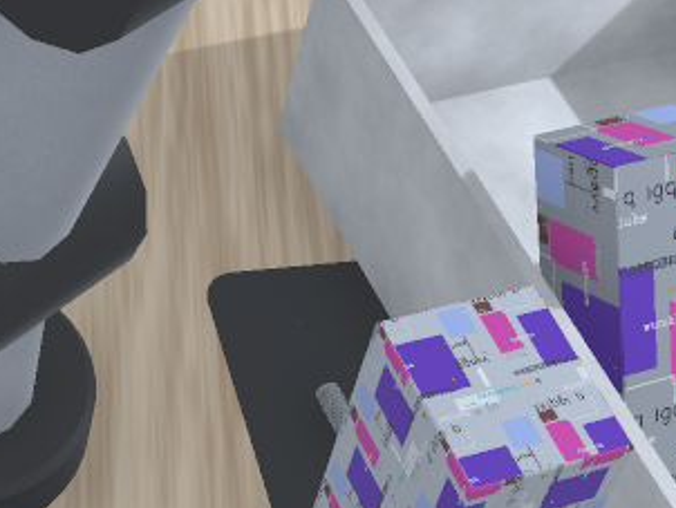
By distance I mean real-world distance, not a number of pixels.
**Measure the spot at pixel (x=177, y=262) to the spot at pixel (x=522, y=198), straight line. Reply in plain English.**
From the spot at pixel (x=177, y=262) to the spot at pixel (x=522, y=198) it is 7.7 in.

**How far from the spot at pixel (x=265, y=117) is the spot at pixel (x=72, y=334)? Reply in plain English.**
Between the spot at pixel (x=72, y=334) and the spot at pixel (x=265, y=117), the distance is 8.5 in.

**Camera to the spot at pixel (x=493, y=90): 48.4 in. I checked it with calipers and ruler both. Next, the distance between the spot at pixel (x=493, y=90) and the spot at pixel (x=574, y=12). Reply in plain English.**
From the spot at pixel (x=493, y=90) to the spot at pixel (x=574, y=12) it is 2.5 in.

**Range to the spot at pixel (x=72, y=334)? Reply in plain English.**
The spot at pixel (x=72, y=334) sits 40.2 in from the camera.

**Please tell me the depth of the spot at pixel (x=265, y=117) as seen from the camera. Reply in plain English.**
The spot at pixel (x=265, y=117) is at a depth of 46.7 in.

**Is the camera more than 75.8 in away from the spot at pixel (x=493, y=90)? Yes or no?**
No.

